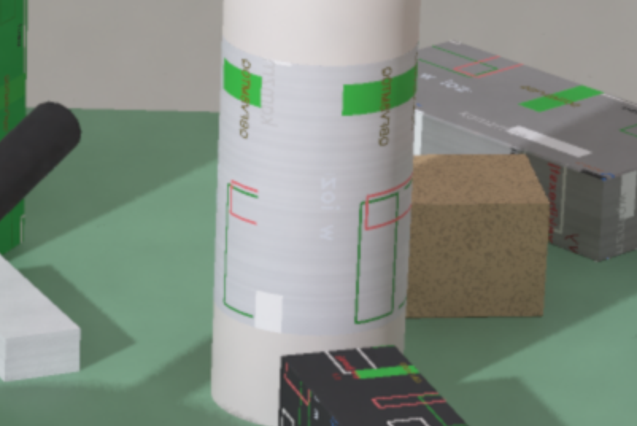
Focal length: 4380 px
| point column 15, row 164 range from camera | 5.4 feet |
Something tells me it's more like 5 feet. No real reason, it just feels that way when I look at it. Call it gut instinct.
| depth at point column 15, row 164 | 5.4 feet |
